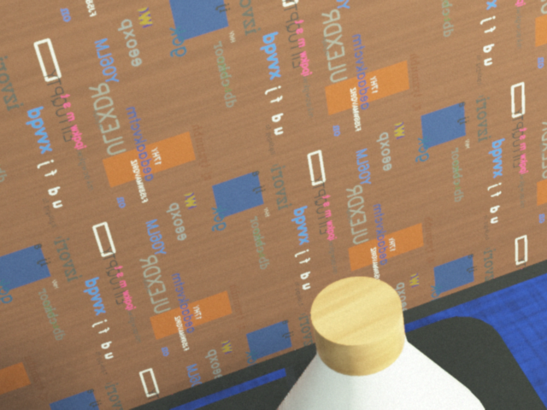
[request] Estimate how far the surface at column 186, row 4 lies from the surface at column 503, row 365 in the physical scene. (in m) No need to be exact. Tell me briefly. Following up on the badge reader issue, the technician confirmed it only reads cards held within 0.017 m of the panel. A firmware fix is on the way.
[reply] About 0.37 m, straight-line.
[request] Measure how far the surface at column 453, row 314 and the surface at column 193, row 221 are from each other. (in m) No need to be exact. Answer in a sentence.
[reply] That's roughly 0.3 m.
